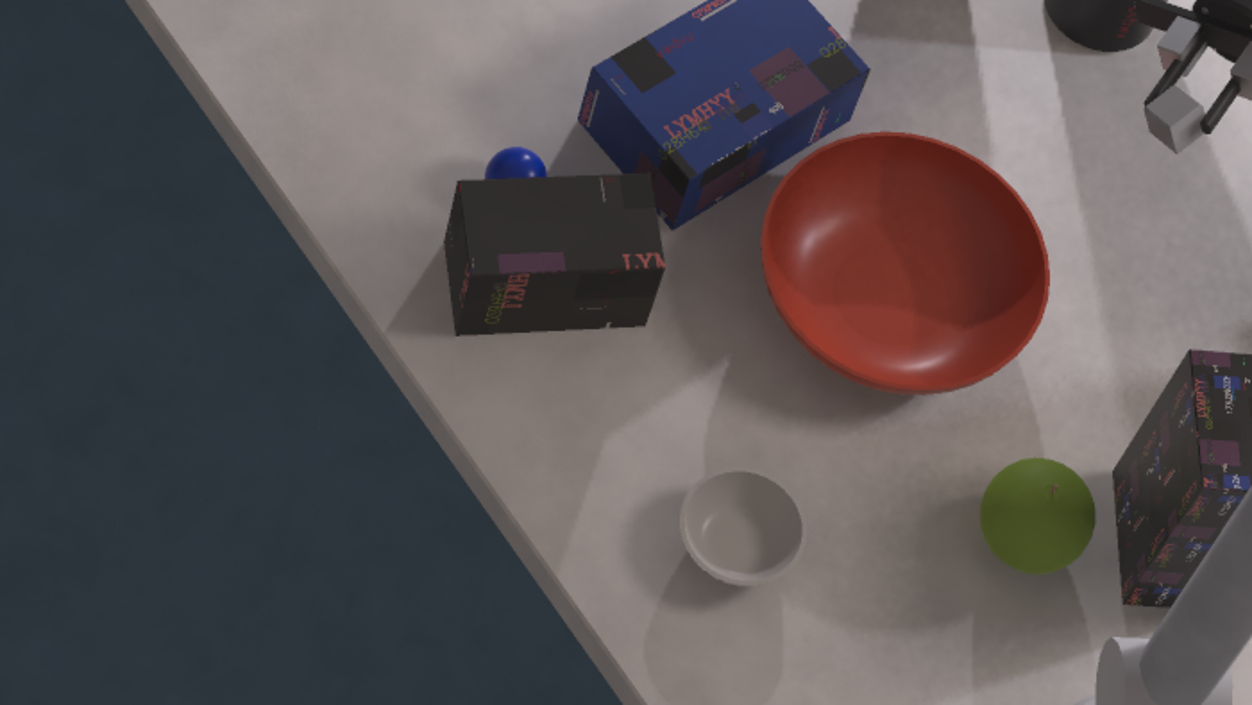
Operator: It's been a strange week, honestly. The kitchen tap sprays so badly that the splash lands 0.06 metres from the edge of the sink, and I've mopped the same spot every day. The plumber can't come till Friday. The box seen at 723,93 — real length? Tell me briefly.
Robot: 0.17 metres.
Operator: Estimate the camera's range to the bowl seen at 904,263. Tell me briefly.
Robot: I'd say 2.17 metres.
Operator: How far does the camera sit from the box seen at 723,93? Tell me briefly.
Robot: Its depth is about 2.14 metres.
